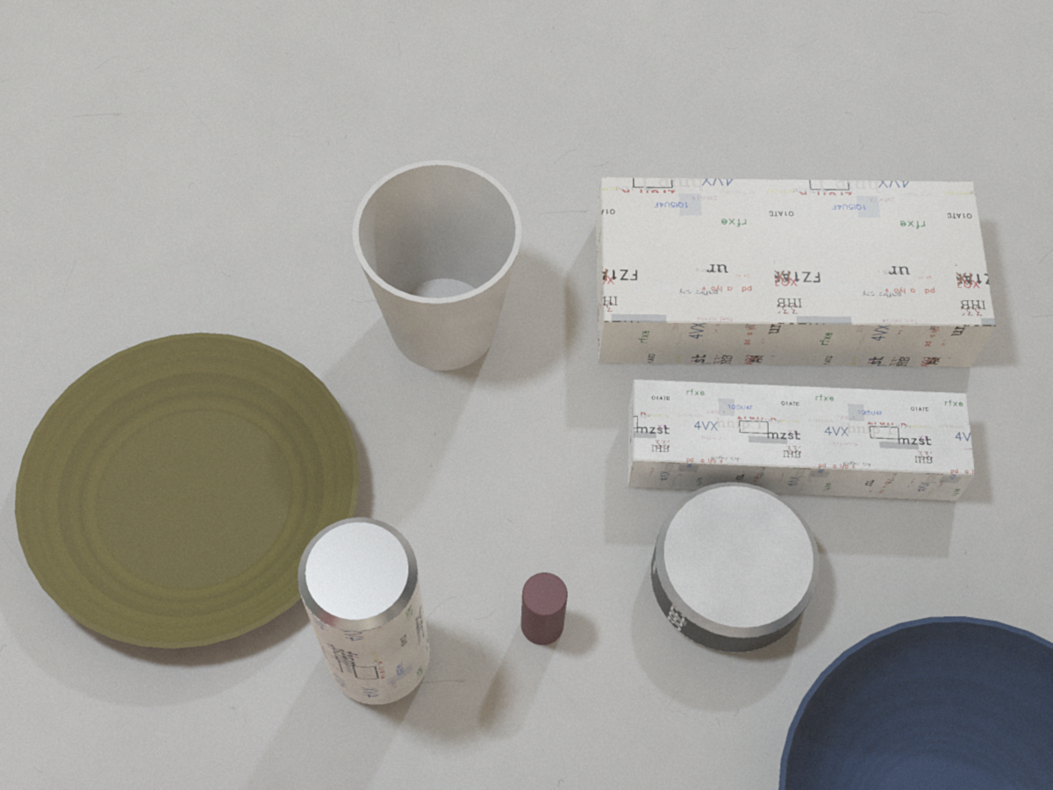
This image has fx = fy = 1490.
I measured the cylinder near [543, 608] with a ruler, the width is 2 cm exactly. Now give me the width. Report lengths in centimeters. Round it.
2 cm

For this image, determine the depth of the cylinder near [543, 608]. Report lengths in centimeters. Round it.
68 cm

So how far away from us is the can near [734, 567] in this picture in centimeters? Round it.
70 cm

